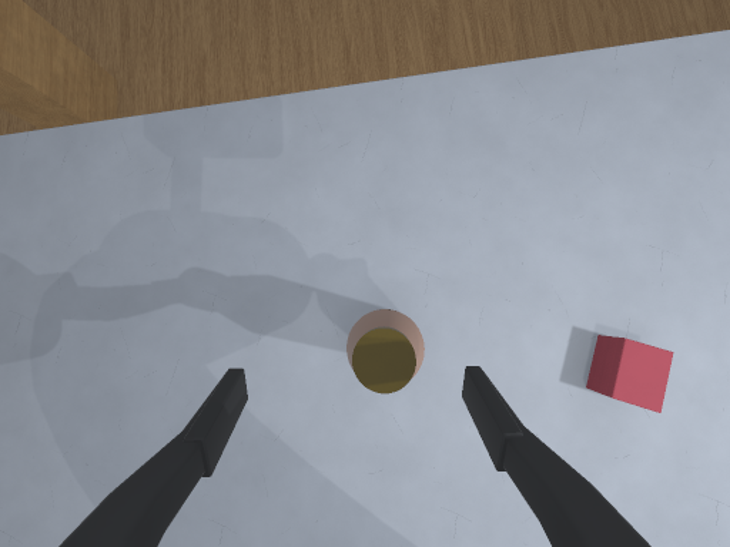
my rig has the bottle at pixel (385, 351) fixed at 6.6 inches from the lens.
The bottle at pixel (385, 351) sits 6.6 inches from the camera.
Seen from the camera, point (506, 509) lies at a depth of 12.2 inches.
